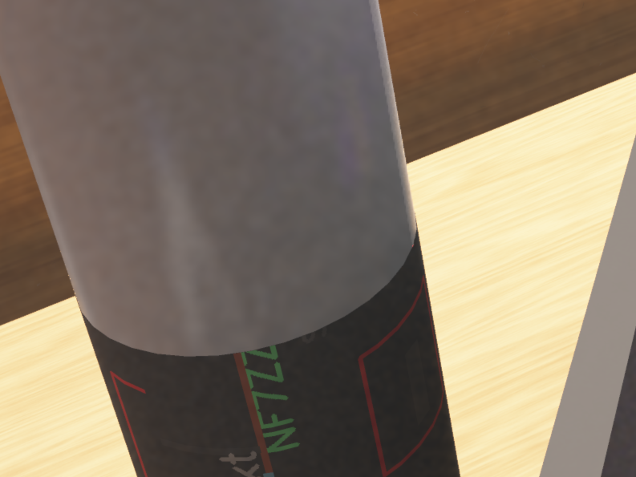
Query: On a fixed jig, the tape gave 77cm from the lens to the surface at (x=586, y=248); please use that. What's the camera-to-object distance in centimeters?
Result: 77
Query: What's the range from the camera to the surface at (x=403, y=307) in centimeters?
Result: 43.7
